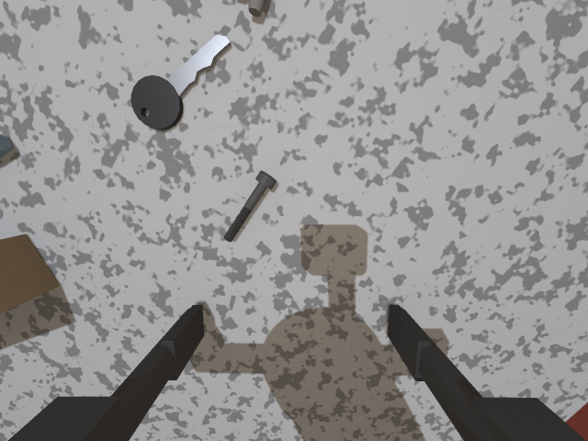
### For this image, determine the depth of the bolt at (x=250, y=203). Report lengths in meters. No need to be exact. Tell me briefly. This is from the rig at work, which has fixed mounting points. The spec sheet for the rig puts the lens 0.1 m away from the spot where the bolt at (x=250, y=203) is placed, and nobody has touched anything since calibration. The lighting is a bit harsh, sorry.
Depth: 0.1 m.

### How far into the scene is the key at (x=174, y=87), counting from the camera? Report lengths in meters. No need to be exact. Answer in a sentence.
That's 0.09 m.

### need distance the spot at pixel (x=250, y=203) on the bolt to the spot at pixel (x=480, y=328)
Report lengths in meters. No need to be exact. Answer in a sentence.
It comes to 0.14 m.

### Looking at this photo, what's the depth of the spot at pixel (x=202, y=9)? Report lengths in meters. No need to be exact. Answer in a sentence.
It's 0.09 m away.

